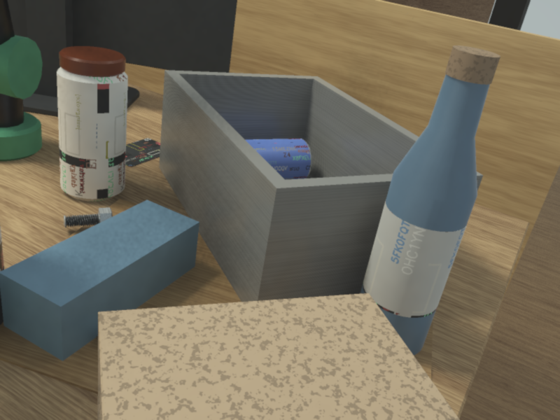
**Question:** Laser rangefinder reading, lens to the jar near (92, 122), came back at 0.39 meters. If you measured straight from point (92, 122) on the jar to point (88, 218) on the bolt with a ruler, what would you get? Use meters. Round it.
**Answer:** Roughly 0.07 meters

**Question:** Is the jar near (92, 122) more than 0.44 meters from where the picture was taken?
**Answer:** Nope

